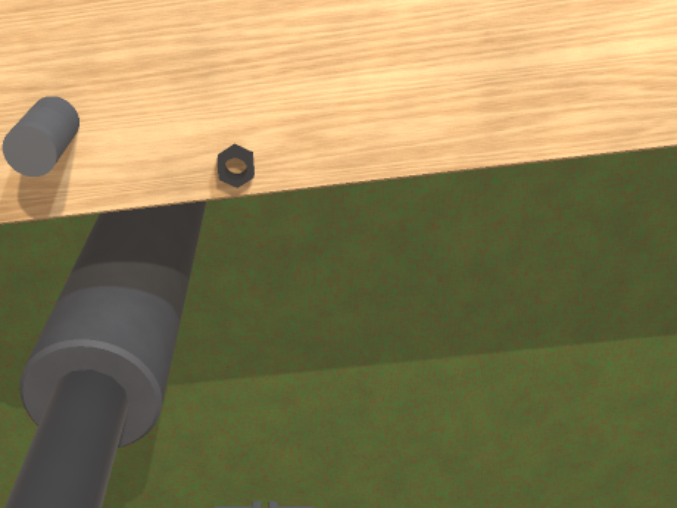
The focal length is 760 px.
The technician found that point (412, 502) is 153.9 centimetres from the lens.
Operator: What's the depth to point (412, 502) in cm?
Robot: 153.9 centimetres
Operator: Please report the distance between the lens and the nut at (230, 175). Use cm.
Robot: approximately 41.7 centimetres
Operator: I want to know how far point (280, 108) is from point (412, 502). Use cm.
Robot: approximately 128.6 centimetres
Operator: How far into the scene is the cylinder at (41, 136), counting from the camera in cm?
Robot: approximately 35.7 centimetres
